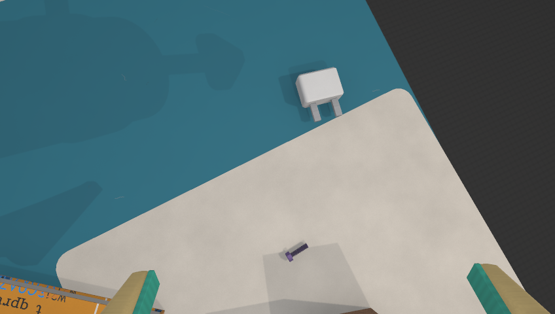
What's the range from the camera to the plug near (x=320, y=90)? 29.6 centimetres
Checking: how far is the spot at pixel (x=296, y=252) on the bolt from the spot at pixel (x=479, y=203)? 116.4 centimetres
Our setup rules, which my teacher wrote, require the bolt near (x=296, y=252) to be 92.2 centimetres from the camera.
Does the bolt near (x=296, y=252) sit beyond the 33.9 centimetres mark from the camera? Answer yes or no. no
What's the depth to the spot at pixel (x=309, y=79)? 29.7 centimetres
